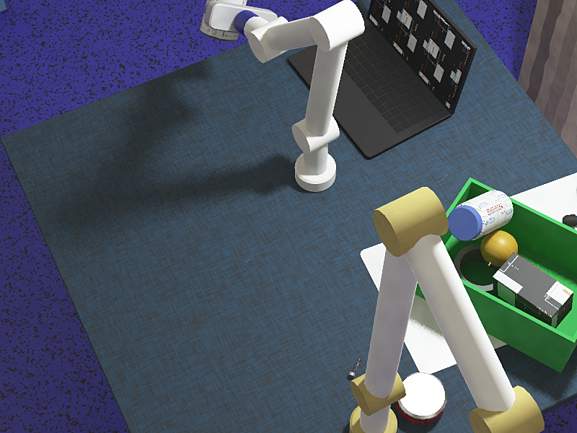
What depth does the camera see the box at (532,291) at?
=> 1.92 m
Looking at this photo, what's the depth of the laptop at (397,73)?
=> 2.32 m
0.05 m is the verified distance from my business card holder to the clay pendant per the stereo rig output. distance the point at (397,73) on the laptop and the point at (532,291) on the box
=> 0.61 m
